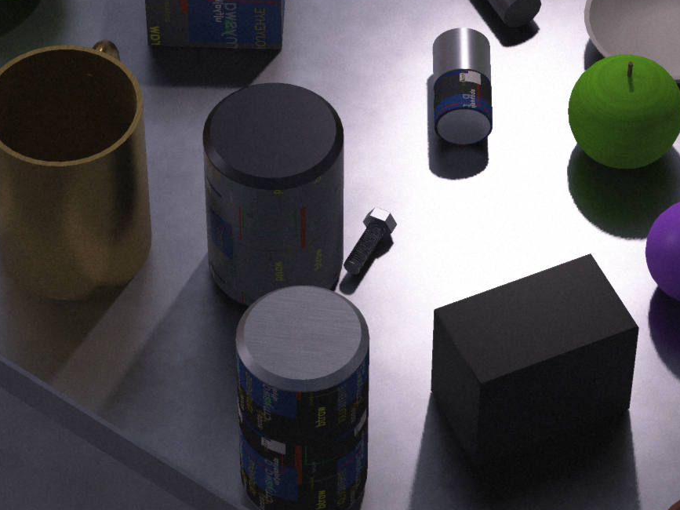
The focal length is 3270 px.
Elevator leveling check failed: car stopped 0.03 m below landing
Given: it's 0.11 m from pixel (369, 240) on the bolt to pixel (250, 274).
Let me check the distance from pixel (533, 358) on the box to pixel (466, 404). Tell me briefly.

Straight-line distance, pixel (533, 358) on the box to pixel (466, 404): 0.07 m.

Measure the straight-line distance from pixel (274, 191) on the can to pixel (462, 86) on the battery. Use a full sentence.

The Euclidean distance from pixel (274, 191) on the can to pixel (462, 86) on the battery measures 0.26 m.

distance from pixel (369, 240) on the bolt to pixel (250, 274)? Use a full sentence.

Measured point to point, pixel (369, 240) on the bolt and pixel (250, 274) are 0.11 m apart.

